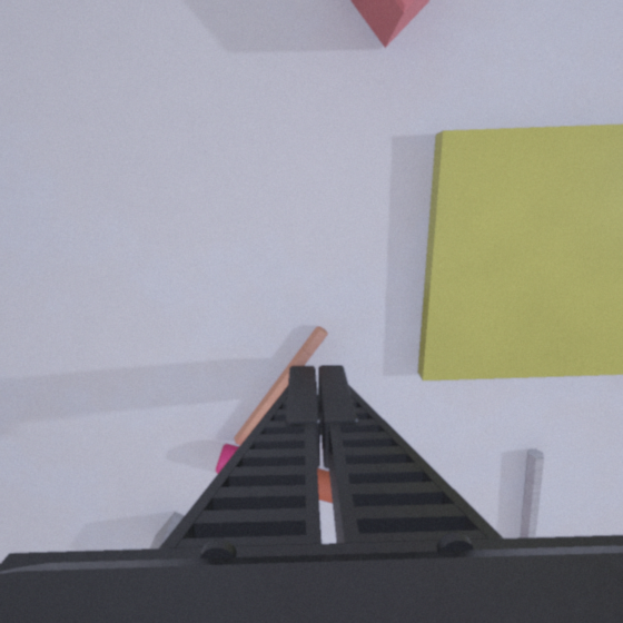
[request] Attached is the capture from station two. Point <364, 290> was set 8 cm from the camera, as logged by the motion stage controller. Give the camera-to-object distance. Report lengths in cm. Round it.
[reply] 8 cm
